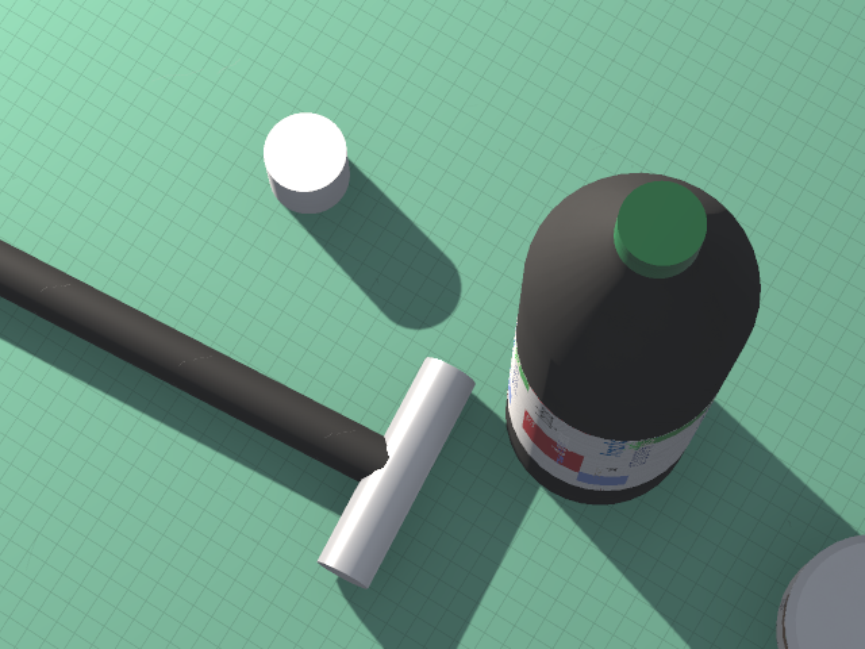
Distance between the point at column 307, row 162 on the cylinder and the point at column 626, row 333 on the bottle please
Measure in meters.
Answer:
0.298 metres
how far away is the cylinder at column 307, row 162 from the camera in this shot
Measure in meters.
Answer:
1.025 metres
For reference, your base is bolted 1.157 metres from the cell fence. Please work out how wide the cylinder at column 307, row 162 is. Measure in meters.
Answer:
0.039 metres
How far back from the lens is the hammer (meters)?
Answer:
1.013 metres
